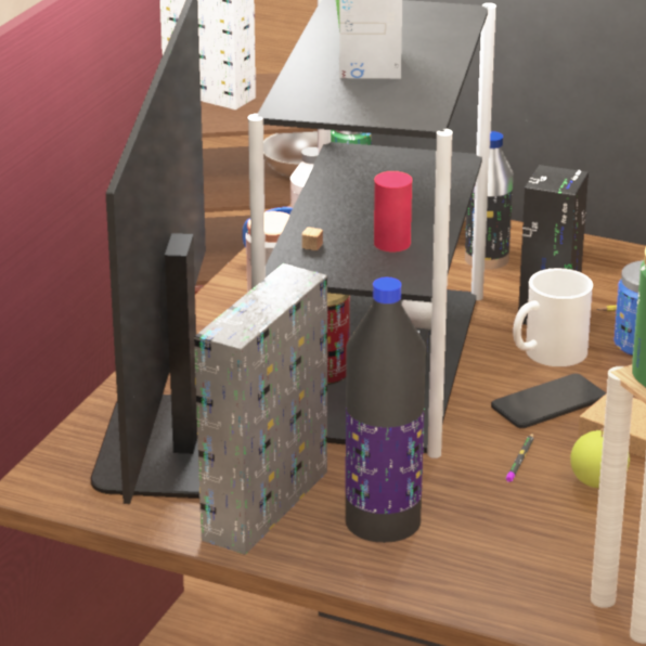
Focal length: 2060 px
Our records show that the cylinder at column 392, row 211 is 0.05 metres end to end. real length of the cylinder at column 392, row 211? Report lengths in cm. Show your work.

Actual size ≈ 5.0 cm, as given
No estimate is needed, so the answer is 5.0 cm.
